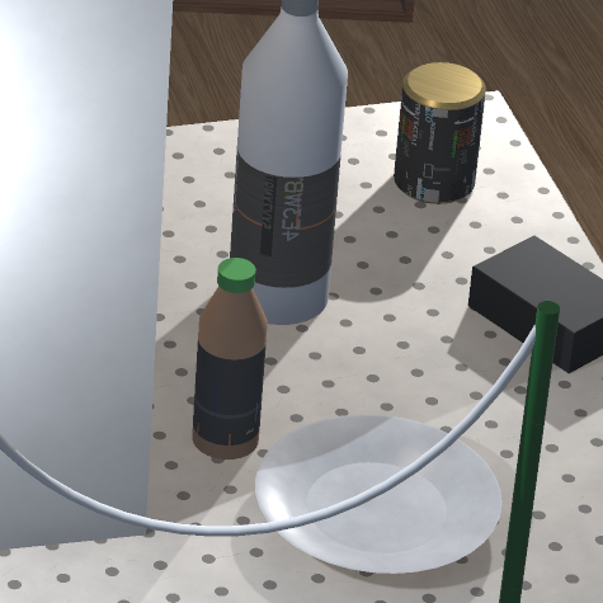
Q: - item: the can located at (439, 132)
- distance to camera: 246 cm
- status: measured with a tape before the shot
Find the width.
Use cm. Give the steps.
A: Depth ~ 246.0 cm (from the question)
Edges: (399, 128), (481, 137)
Span in pixels = sqrt((481 - 399)**2 + (137 - 128)**2) = 82 px
Focal length ~ 3450 px
Actual span = depth * span in pixels / focal length = 246.0 * 82 / 3450 = 5.8 cm
